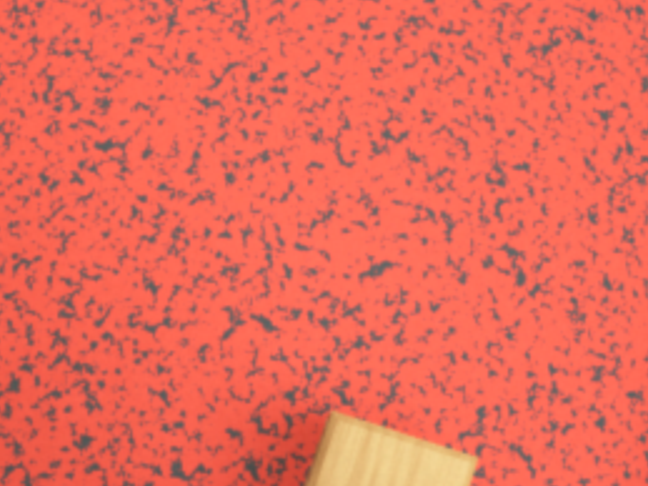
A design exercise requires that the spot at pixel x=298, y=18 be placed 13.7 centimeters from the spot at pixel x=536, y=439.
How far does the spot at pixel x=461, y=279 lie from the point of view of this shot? About 18.3 centimeters.
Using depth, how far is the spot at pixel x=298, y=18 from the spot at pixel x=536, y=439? Looks like 11.5 centimeters.
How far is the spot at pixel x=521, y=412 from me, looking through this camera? The spot at pixel x=521, y=412 sits about 17.6 centimeters away.
